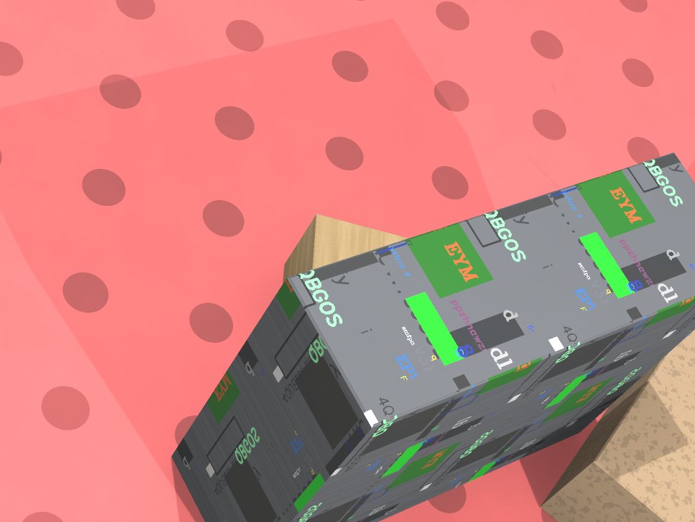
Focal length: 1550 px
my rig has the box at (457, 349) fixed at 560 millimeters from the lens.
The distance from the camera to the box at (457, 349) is 560 millimeters.
